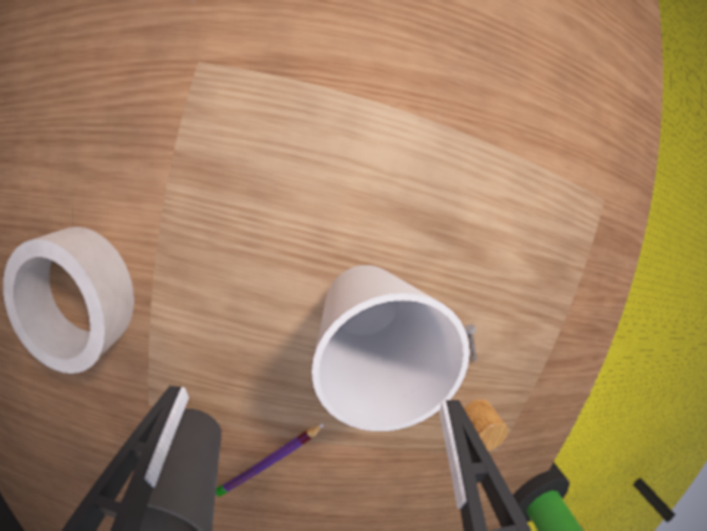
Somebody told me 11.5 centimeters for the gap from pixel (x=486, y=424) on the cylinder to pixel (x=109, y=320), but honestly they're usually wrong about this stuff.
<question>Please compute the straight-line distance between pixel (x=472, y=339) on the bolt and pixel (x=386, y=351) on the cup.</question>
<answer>roughly 8 centimeters</answer>
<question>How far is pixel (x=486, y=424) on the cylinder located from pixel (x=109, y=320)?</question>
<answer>roughly 29.9 centimeters</answer>
